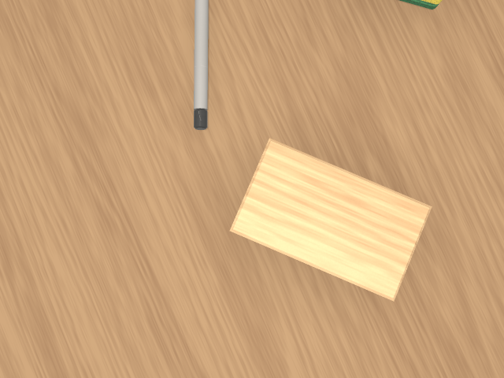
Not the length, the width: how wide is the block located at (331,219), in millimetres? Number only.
52

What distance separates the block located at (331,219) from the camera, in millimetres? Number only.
265

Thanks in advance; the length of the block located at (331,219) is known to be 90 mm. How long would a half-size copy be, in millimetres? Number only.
45

